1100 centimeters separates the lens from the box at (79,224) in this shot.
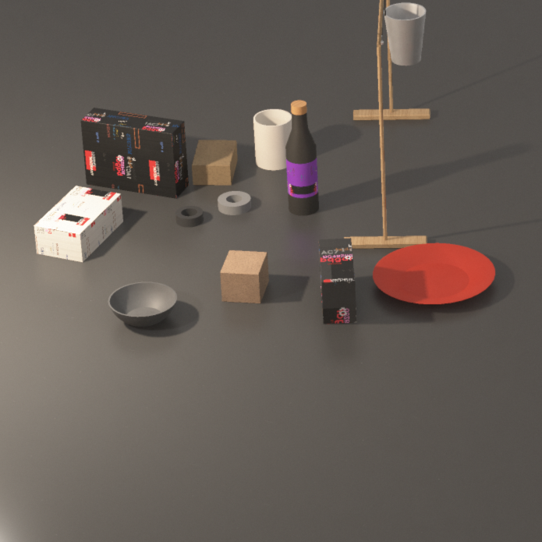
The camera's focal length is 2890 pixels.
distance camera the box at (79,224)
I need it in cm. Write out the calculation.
Depth ~ 1100.0 cm (your figure)
So the depth is 1100.0 cm.
